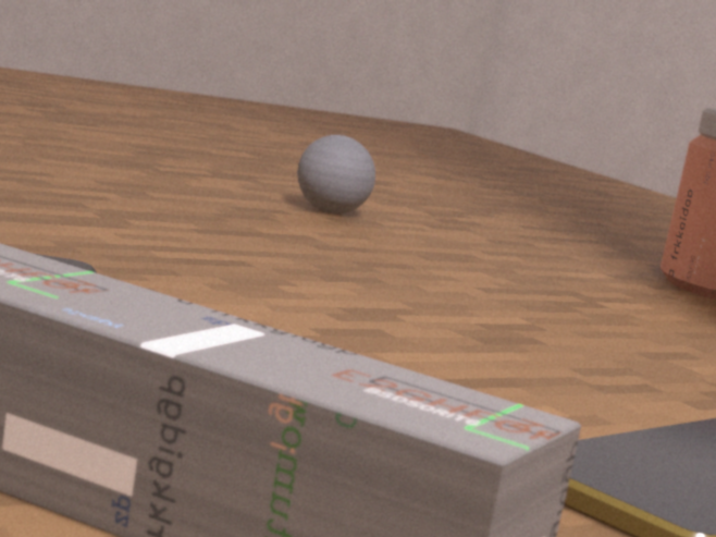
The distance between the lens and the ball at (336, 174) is 78.3 centimetres.
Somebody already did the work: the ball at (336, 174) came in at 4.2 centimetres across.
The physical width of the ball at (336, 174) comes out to 4.2 centimetres.
